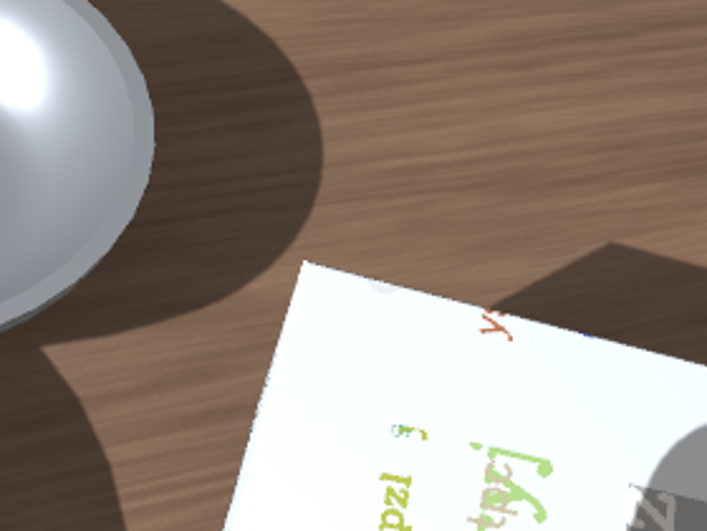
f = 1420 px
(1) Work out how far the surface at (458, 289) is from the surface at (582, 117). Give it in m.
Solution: 0.052
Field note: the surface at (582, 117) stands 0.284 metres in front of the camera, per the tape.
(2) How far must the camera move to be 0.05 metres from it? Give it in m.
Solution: 0.234
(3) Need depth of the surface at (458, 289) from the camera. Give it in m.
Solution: 0.255
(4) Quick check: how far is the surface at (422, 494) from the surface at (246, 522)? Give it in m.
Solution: 0.021
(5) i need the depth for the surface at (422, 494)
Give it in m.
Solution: 0.175
